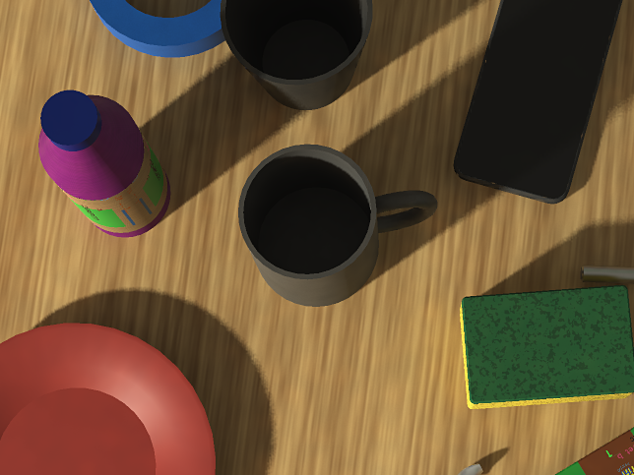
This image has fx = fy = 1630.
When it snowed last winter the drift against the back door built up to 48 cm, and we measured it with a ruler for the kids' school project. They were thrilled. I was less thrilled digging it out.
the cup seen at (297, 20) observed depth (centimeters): 104
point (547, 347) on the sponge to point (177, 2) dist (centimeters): 33
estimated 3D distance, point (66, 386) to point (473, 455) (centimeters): 25
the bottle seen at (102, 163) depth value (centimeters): 89
